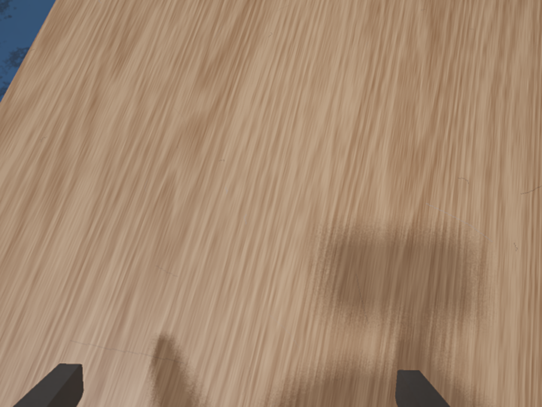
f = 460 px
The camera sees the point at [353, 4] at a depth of 0.249m.
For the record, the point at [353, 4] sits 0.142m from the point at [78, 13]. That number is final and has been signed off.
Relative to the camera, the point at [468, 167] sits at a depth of 0.221m.
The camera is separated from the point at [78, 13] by 0.23m.
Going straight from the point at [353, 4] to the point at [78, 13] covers 0.142m.
